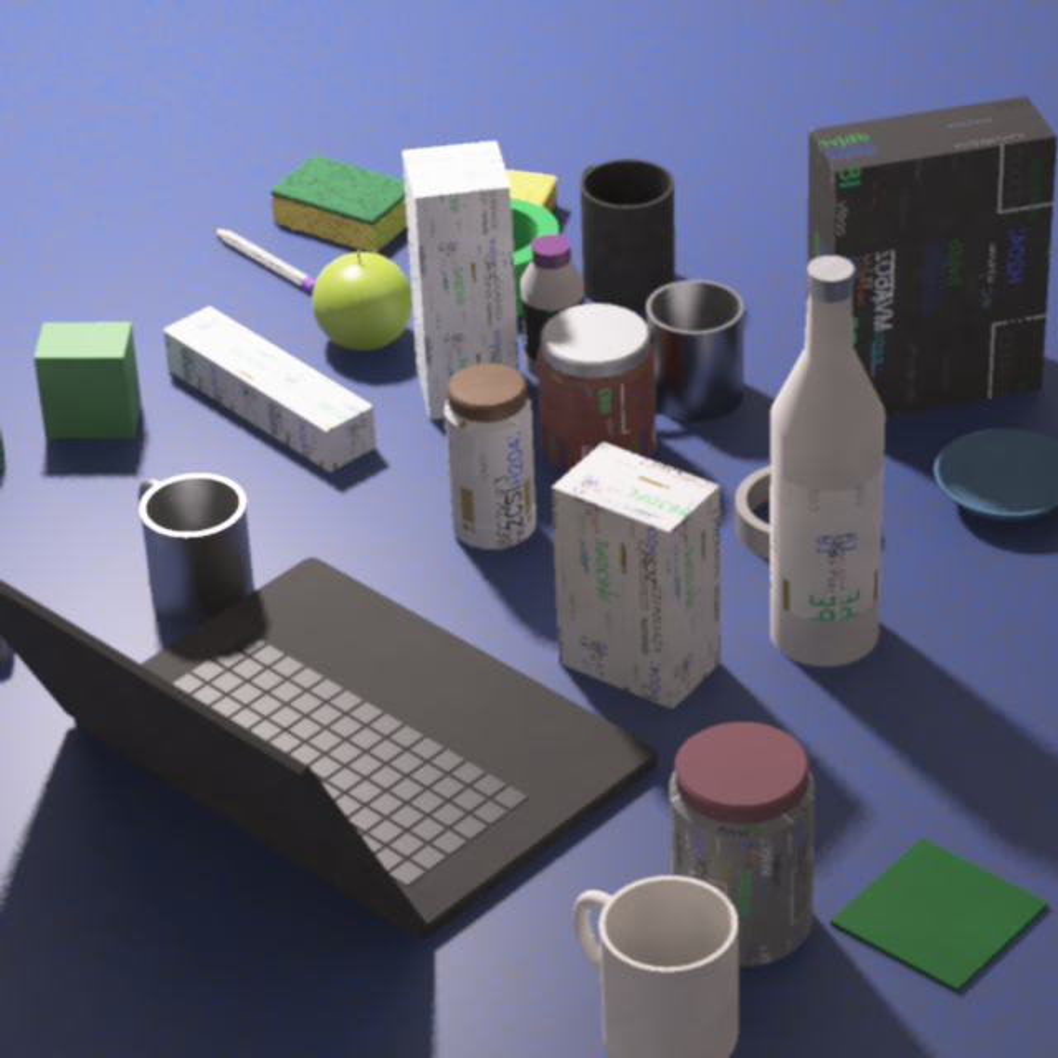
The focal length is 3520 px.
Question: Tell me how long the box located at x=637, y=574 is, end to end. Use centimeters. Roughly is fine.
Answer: Roughly 17 centimetres.

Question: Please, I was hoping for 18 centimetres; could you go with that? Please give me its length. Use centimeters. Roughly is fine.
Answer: Roughly 17 centimetres.

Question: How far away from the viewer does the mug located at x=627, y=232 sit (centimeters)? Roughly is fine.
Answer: Roughly 274 centimetres.

